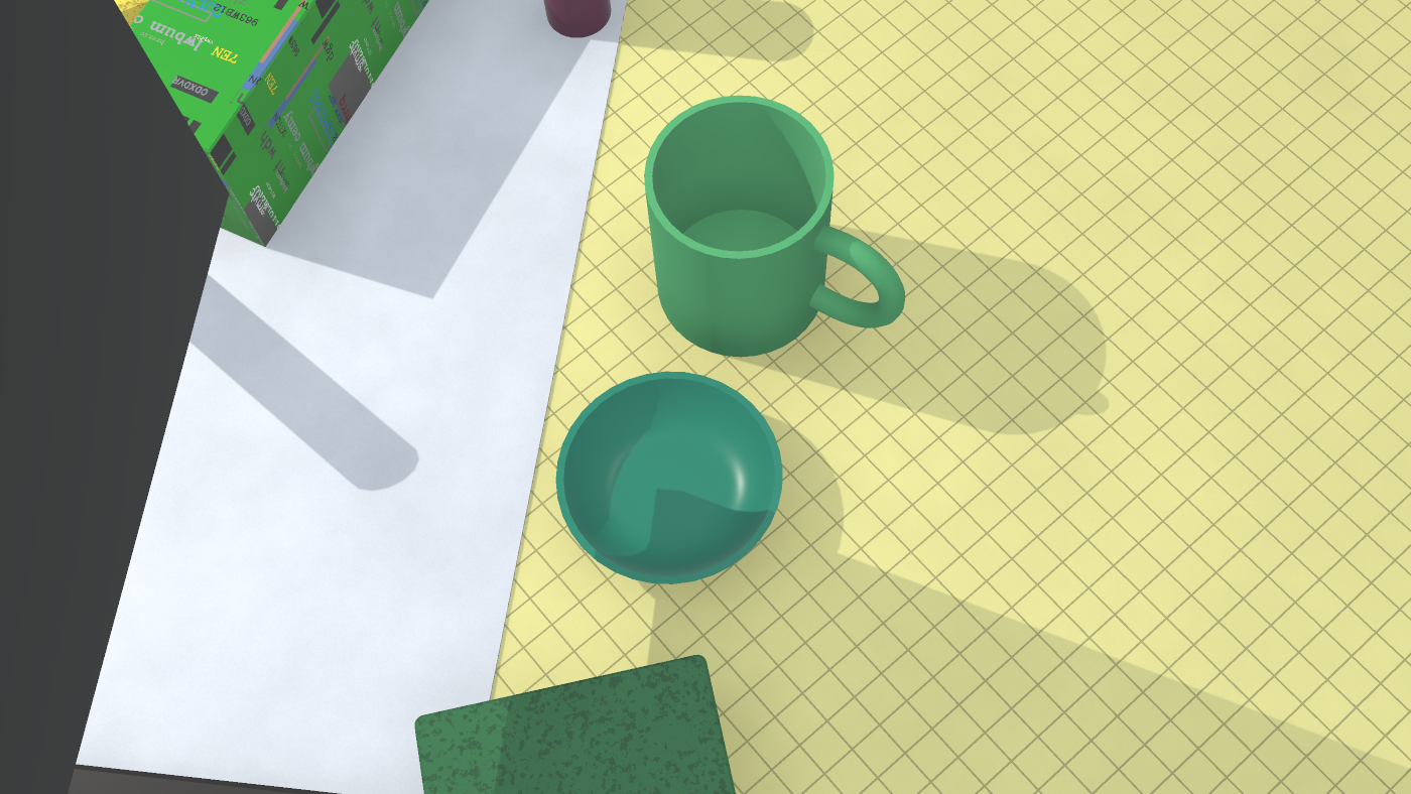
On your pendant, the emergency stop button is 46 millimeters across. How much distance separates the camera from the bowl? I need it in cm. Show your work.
True size ≈ 8.6 cm
Edge pixels: (568, 528), (769, 427)
Size in pixels = √((769 − 568)² + (528 − 427)²) = 225 px
Focal length ≈ 1560 px
Depth = focal length × true size / size in pixels = 1560 × 8.6 / 225 = 59.6 cm
